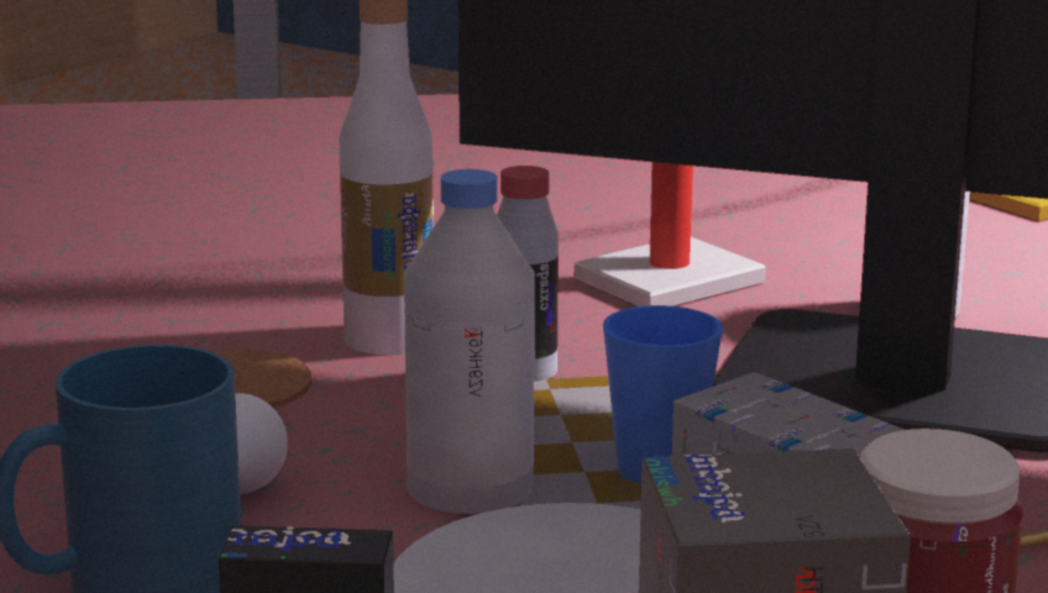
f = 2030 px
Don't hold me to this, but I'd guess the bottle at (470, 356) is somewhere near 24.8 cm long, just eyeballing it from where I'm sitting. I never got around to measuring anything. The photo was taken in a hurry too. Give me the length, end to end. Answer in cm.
18.4 cm
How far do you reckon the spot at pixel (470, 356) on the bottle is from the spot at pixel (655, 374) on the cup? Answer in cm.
10.5 cm
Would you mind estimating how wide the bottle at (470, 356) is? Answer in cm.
6.7 cm
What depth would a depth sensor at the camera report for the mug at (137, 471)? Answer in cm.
94.7 cm
